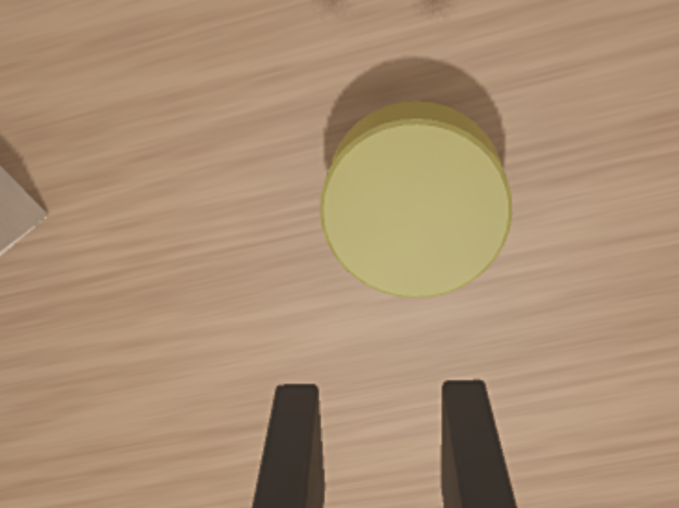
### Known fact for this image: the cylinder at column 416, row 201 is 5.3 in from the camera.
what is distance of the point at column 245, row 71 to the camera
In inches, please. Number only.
5.7

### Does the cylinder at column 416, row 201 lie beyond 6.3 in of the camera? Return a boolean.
False

